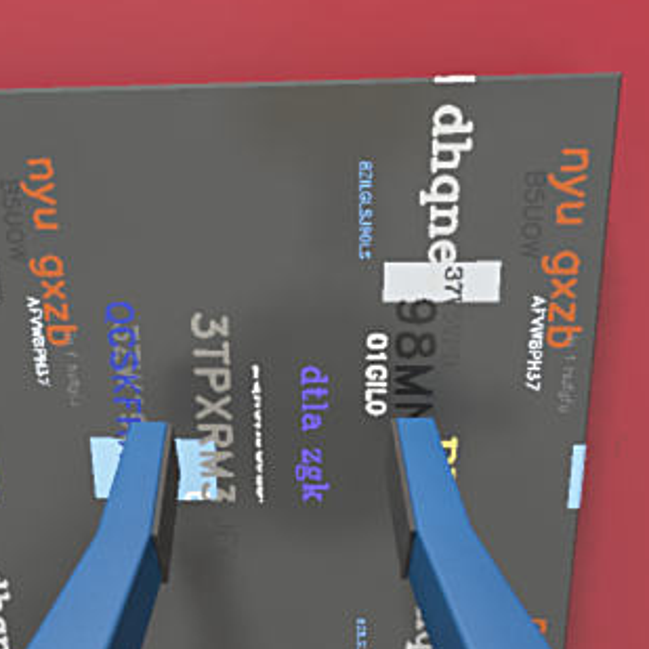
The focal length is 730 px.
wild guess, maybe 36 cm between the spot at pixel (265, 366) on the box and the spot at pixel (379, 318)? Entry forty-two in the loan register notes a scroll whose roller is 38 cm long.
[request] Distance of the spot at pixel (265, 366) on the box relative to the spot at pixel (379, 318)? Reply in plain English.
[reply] From the spot at pixel (265, 366) on the box to the spot at pixel (379, 318) it is 2.4 cm.
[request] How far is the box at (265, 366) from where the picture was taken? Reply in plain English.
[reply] Along the camera's viewing axis, the box at (265, 366) is 14.4 cm out.
